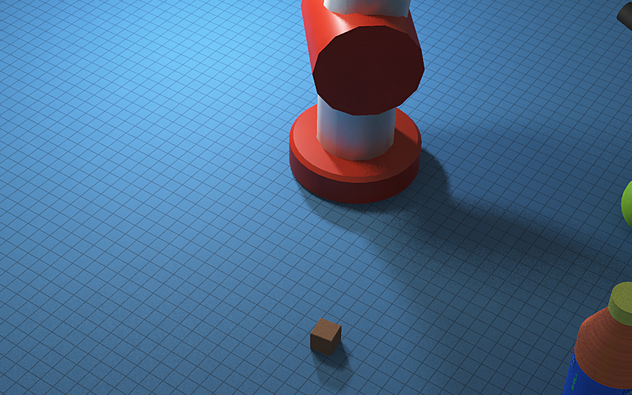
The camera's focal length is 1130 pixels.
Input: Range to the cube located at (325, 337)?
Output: 0.942 m
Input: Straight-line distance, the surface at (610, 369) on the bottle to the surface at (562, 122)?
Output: 0.433 m
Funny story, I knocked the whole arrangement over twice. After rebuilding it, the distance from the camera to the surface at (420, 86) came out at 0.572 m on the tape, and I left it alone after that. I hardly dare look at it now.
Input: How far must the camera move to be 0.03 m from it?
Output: 0.542 m
